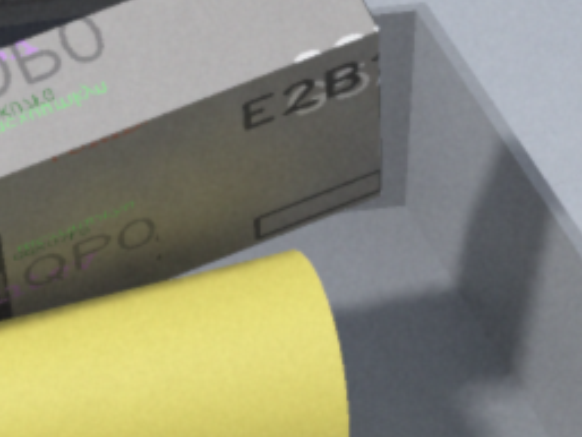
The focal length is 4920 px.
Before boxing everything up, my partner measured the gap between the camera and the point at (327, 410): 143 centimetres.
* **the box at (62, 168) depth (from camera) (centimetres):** 140
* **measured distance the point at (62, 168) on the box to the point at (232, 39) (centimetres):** 6
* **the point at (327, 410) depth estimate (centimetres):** 143
